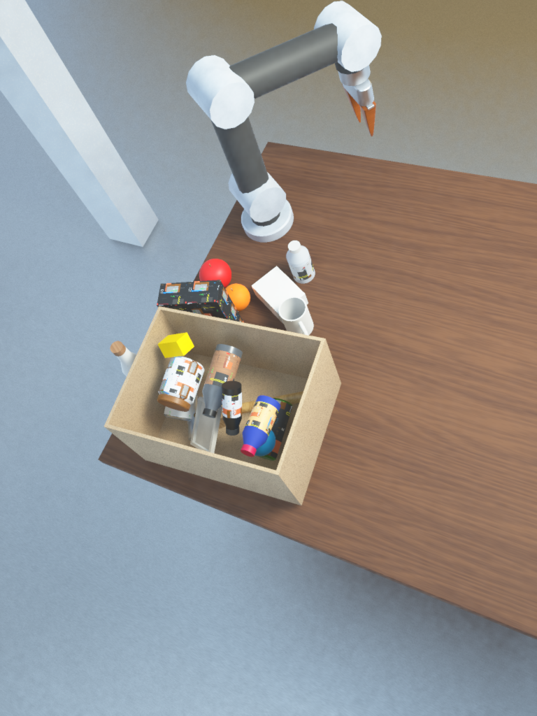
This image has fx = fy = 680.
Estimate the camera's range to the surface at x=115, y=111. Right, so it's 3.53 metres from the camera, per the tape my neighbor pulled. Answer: 3.53 metres
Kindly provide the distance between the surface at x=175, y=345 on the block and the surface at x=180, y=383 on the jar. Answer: 0.09 metres
